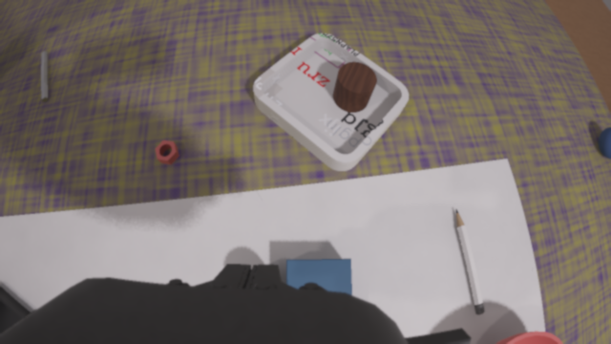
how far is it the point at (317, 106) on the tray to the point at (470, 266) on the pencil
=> Approximately 6.9 inches.
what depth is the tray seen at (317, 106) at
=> Approximately 9.8 inches.
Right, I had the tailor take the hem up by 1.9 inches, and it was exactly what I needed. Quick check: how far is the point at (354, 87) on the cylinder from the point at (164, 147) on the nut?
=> Approximately 6 inches.
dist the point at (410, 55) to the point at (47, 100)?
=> Approximately 14.9 inches.
